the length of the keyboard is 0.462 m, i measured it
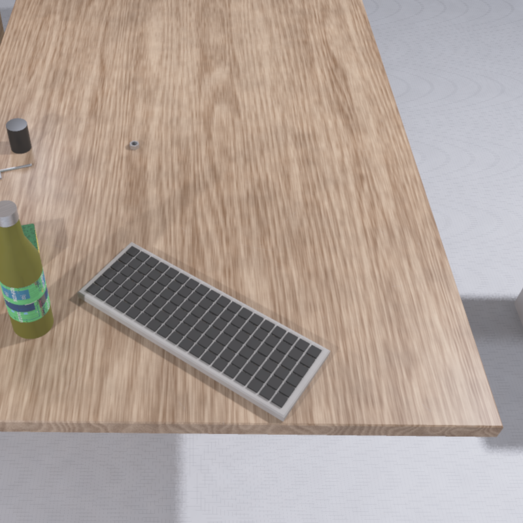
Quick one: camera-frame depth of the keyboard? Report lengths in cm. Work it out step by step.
Real span = 46.2 cm (as stated)
Edge pixels: (107, 265), (307, 386)
Span in pixels = sqrt((307 - 107)^2 + (386 - 265)^2) = 234 px
Focal length: about 690 px
Distance from the camera = focal length * real span / span in pixels = 690 * 46.2 / 234 = 136.2 cm
